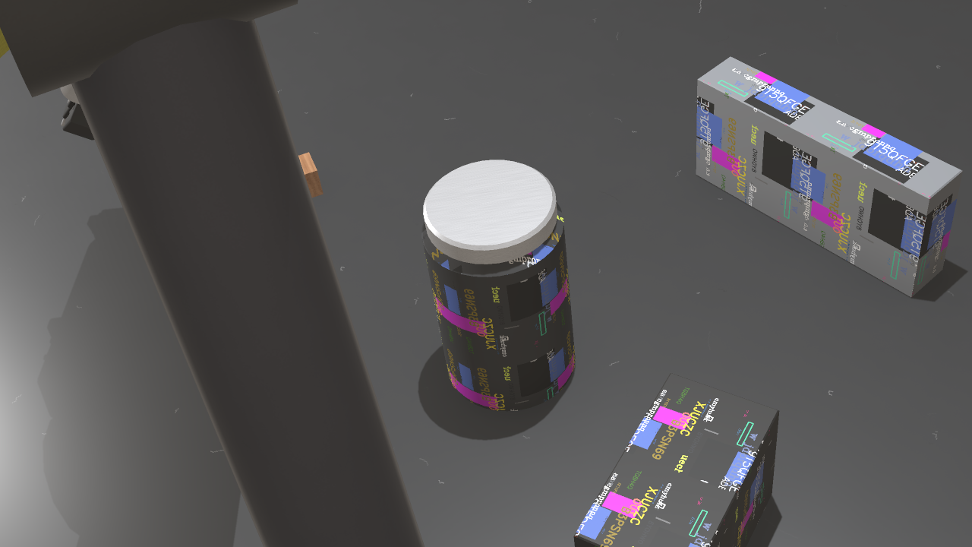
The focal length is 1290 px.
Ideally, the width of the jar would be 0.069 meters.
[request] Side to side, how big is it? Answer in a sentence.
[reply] Measured across, the jar comes to 0.082 meters.
